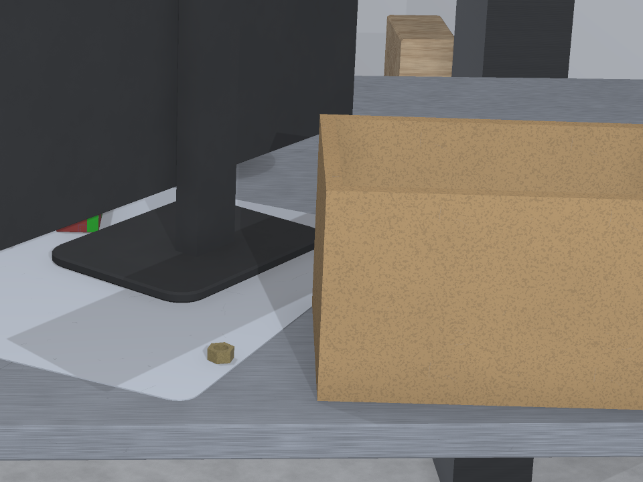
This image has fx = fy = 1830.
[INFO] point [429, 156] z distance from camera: 1.5 metres
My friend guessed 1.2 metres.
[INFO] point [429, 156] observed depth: 1.5 metres
